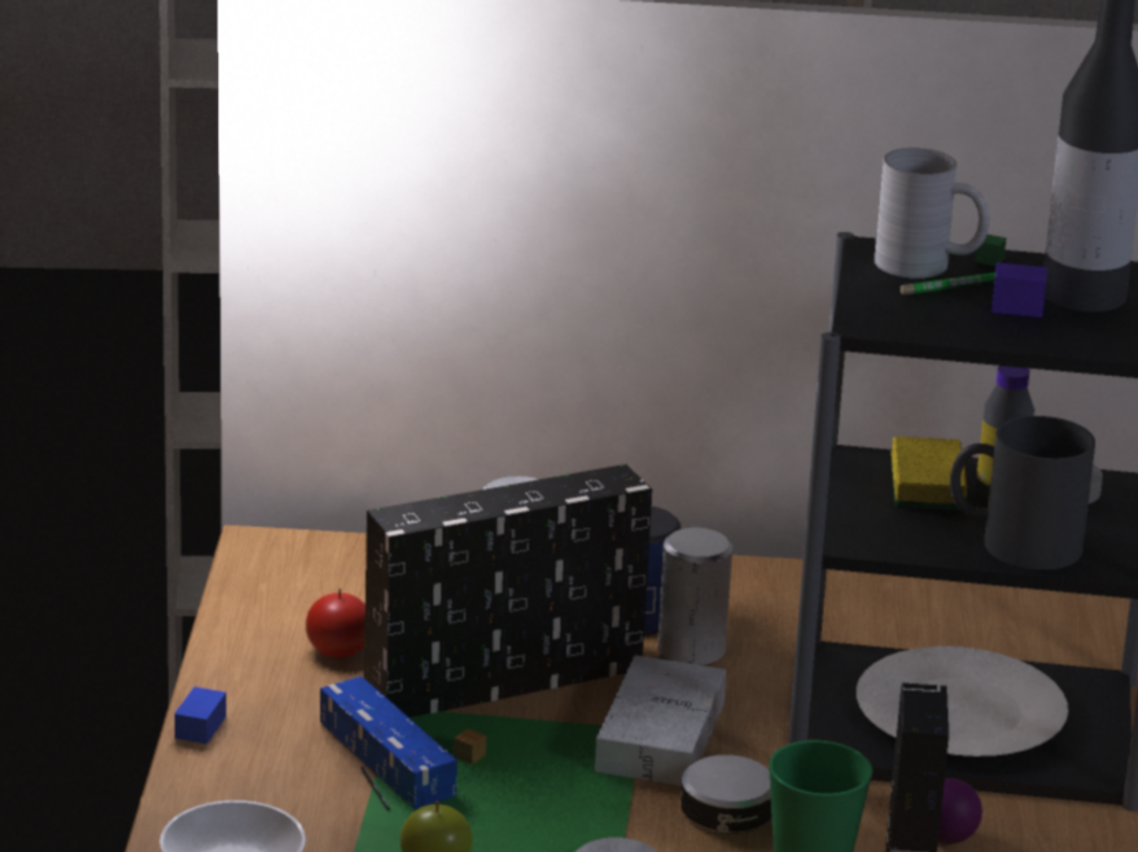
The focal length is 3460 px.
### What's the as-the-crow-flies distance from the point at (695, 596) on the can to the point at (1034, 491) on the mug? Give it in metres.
A string stretched from the point at (695, 596) on the can to the point at (1034, 491) on the mug would measure 0.41 m.

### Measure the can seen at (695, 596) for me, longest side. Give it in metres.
The overall length of the can seen at (695, 596) works out to 0.13 m.

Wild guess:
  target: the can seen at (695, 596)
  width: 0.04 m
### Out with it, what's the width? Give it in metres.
The width of the can seen at (695, 596) is 0.07 m.

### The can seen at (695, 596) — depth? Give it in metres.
The can seen at (695, 596) is at a depth of 3.3 m.

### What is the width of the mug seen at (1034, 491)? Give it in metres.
The true width of the mug seen at (1034, 491) is 0.13 m.

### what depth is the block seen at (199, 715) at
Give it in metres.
In camera coordinates, the block seen at (199, 715) has a depth of 3.16 m.

